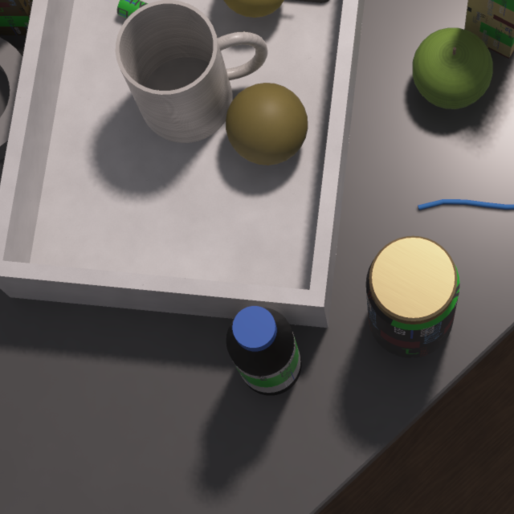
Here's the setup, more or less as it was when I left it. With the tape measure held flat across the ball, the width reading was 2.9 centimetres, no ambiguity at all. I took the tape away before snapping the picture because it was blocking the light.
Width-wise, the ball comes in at 2.9 centimetres.
